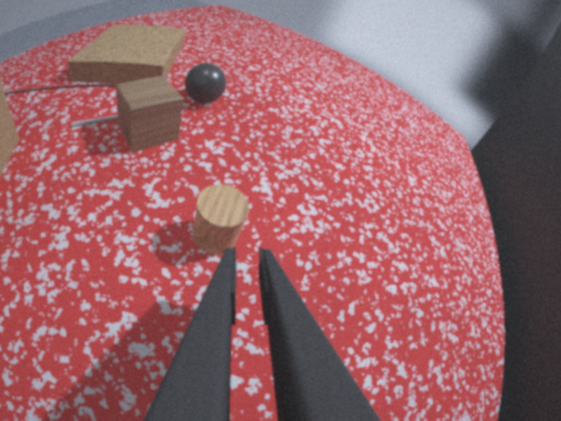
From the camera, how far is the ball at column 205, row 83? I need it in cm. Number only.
22.2

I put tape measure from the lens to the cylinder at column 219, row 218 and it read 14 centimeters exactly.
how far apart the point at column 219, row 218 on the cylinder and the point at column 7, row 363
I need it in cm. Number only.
15.2

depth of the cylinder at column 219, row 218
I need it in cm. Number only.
14

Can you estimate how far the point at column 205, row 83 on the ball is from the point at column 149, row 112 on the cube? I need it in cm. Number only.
7.8

